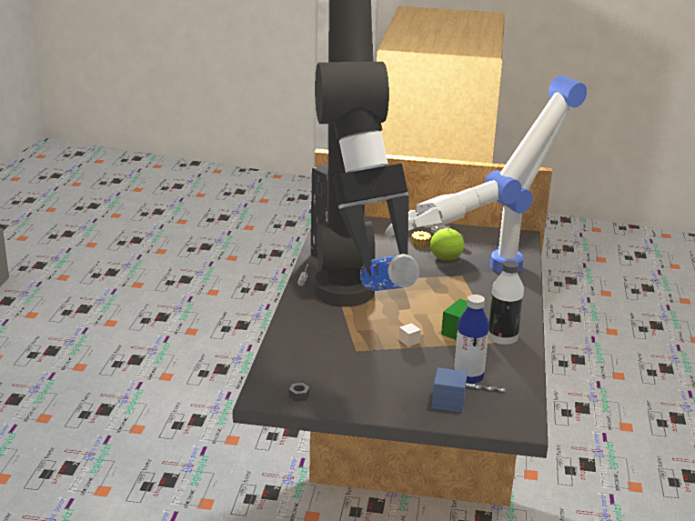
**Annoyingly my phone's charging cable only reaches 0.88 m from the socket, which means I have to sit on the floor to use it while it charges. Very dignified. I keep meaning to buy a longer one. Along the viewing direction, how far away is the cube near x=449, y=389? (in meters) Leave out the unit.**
1.83

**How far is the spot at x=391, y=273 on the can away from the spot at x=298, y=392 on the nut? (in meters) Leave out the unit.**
0.33

